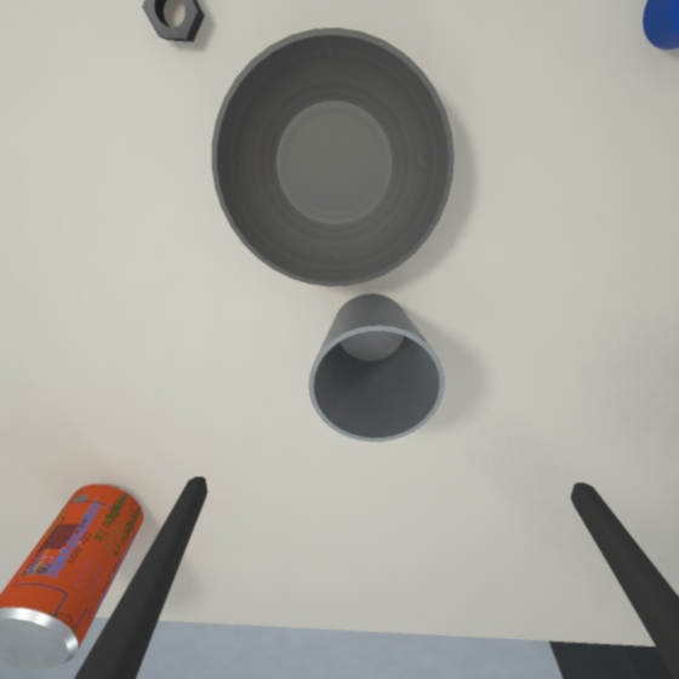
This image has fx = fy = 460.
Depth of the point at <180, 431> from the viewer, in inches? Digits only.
15
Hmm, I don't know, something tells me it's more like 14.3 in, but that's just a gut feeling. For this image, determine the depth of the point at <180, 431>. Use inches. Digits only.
15
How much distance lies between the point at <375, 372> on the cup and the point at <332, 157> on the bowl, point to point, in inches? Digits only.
5.8
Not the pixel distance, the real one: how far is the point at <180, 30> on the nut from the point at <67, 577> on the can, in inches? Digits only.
14.3
